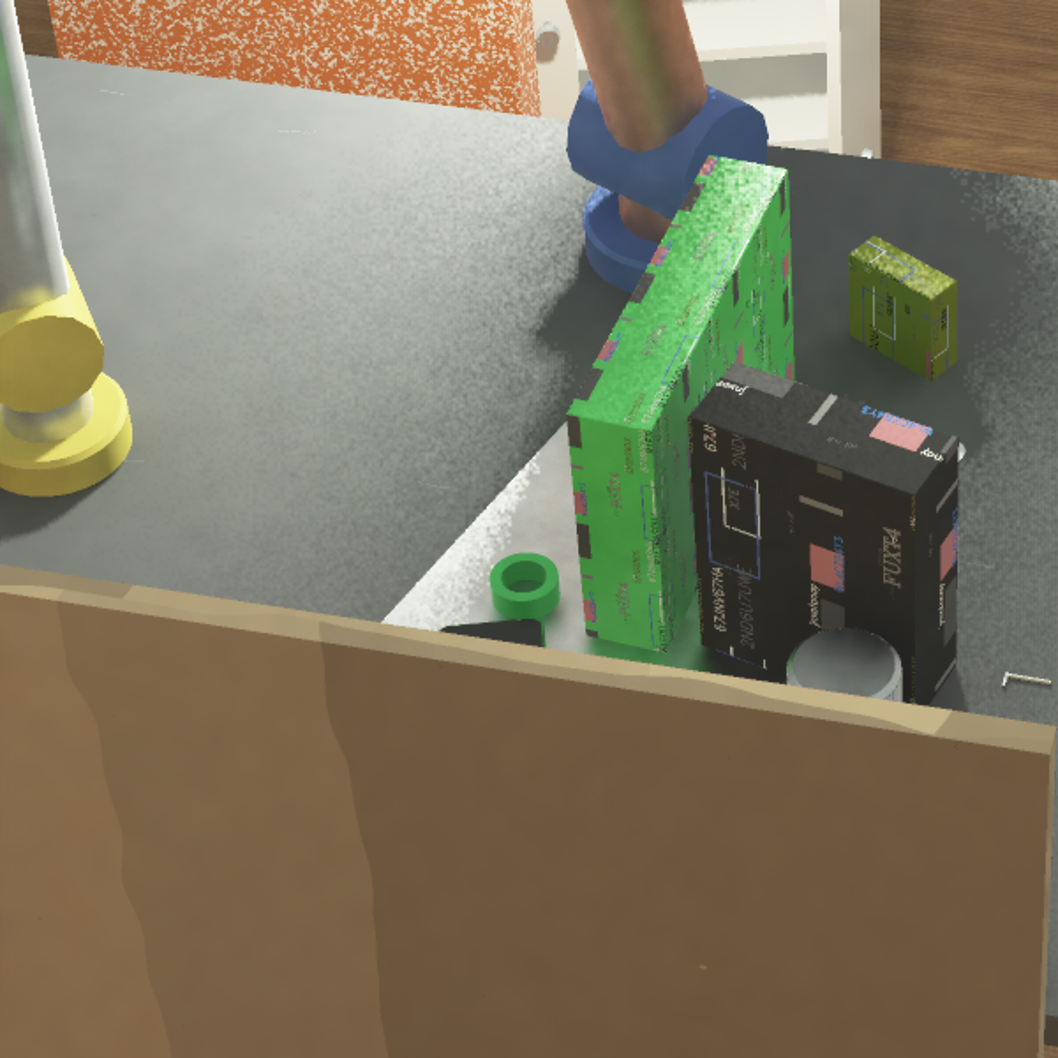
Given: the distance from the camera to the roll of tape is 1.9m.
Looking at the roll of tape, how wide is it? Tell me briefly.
0.04m wide.

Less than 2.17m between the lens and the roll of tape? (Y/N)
Y

